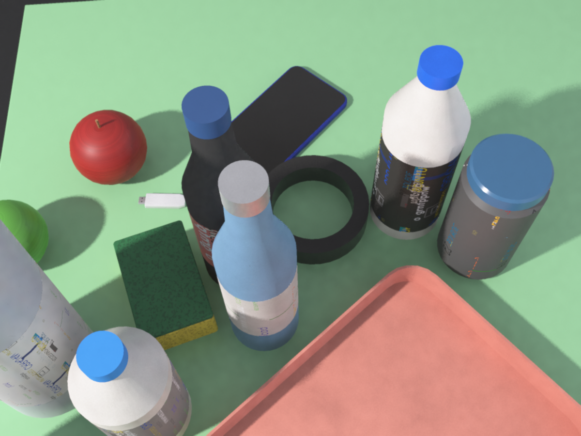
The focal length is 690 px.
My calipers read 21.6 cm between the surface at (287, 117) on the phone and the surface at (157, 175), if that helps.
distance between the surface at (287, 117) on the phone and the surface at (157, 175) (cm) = 21.6
